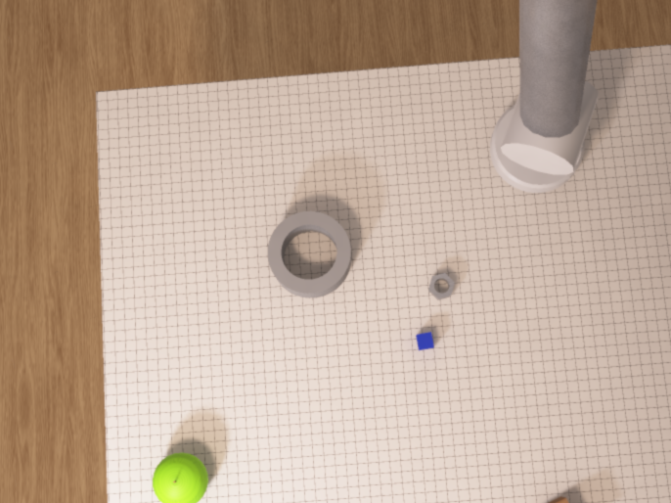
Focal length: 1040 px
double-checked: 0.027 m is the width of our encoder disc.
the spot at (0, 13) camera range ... 2.47 m
